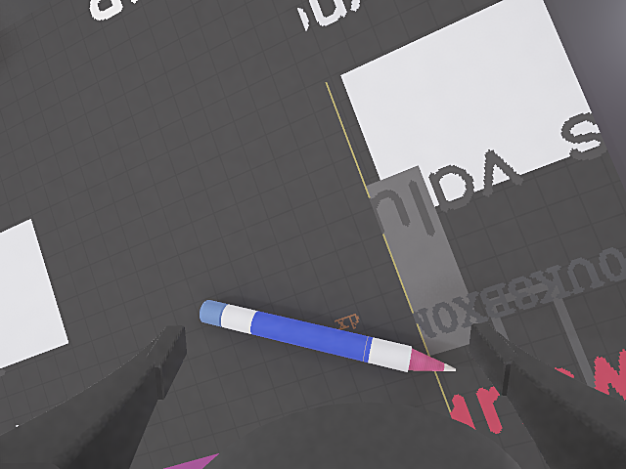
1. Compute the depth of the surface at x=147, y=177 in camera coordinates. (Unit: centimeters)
approximately 21.4 centimeters
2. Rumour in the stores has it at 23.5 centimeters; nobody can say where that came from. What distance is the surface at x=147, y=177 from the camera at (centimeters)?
approximately 21.4 centimeters
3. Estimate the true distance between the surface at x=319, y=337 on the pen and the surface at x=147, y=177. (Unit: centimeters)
approximately 11.7 centimeters
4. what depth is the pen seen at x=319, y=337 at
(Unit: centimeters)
approximately 18.3 centimeters
